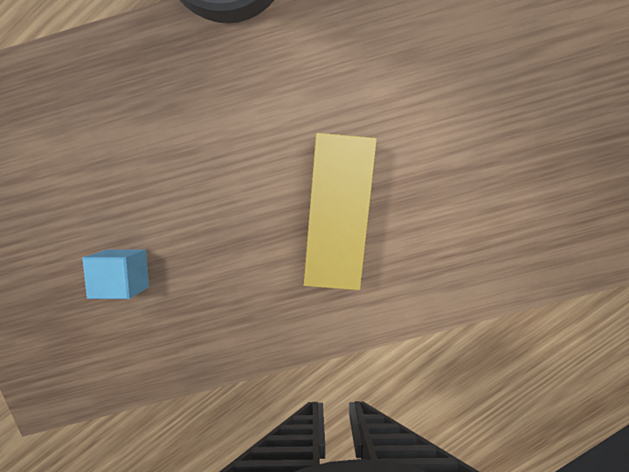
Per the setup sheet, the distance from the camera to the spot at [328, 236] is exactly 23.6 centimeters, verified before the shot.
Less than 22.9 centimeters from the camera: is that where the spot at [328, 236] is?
No.
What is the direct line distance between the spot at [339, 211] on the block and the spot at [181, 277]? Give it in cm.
Roughly 14.5 centimeters.
